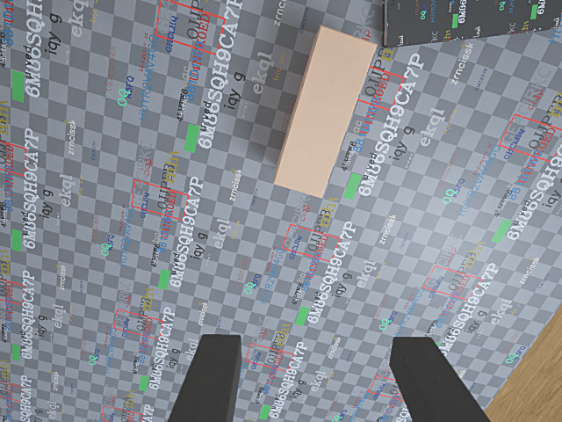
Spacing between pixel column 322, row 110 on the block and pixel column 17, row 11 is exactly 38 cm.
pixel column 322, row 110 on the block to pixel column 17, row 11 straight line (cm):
38
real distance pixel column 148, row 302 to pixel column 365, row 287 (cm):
34
